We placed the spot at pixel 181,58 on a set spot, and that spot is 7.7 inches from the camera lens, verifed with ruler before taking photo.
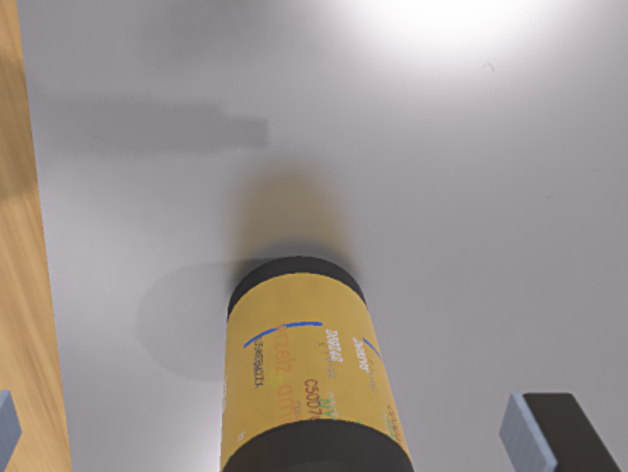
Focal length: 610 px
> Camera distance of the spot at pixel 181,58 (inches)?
7.7 inches
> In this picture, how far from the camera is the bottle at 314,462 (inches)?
5.8 inches
